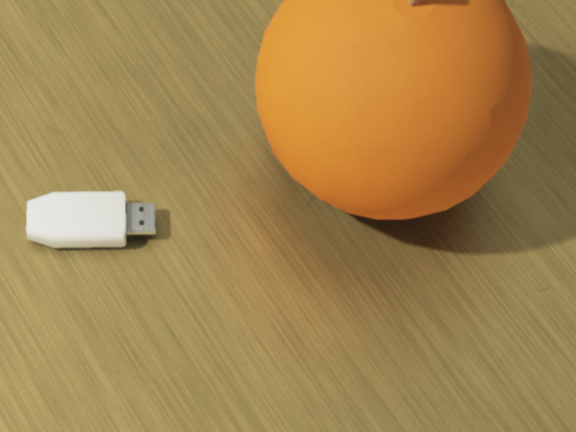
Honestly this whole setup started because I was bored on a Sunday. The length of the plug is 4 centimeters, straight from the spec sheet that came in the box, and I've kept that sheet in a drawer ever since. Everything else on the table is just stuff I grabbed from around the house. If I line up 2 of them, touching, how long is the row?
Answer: 8 centimeters.
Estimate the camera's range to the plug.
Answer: About 43.7 centimeters.
